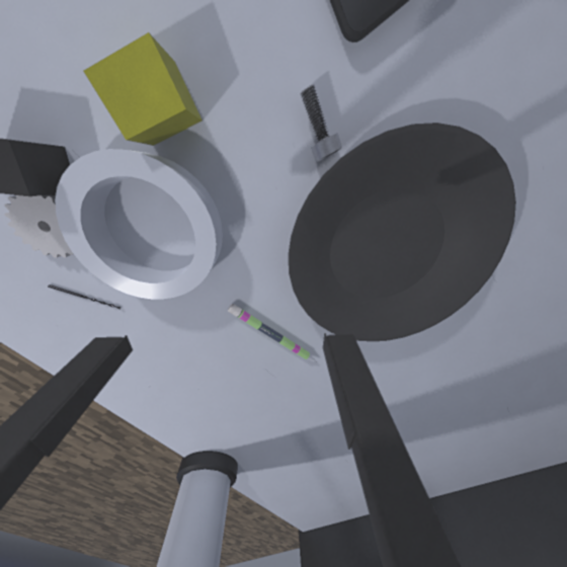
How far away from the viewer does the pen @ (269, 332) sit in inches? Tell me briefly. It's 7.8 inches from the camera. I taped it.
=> The distance from the camera to the pen @ (269, 332) is 7.8 inches.
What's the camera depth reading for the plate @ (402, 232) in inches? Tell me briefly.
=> The depth of the plate @ (402, 232) is 6.5 inches.
